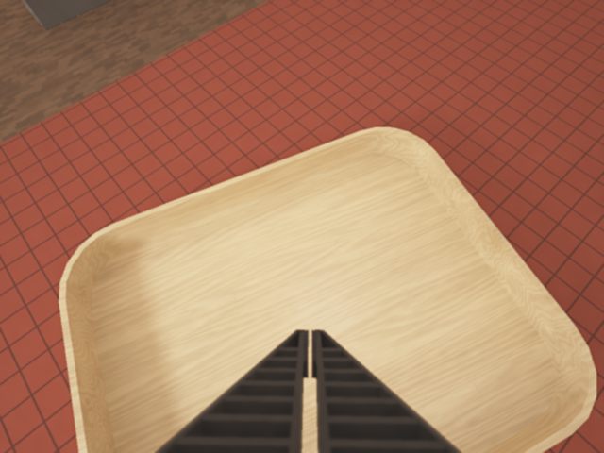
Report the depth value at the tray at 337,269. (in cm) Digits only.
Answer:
23.6
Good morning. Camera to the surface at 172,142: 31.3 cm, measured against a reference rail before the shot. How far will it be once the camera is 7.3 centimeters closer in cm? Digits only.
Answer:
24
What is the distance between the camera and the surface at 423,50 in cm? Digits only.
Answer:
36.3
